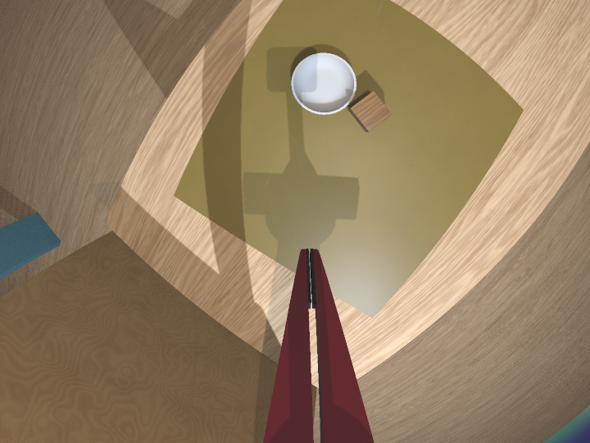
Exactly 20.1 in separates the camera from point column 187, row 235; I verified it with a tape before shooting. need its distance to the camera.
20.1 in from the camera.
